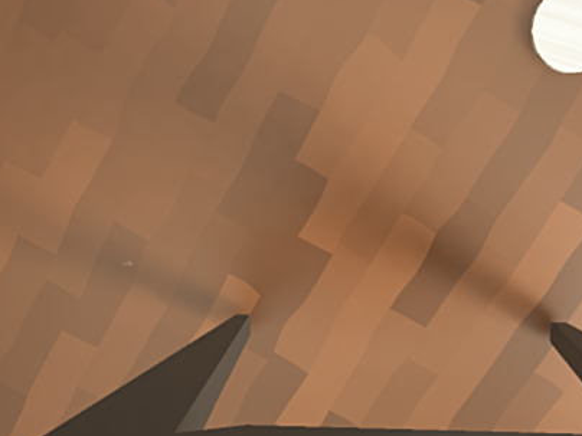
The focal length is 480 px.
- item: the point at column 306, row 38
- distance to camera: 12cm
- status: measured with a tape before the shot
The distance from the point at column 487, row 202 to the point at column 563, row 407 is 6cm.
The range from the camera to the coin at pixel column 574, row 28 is 11cm.
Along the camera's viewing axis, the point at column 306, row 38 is 12cm out.
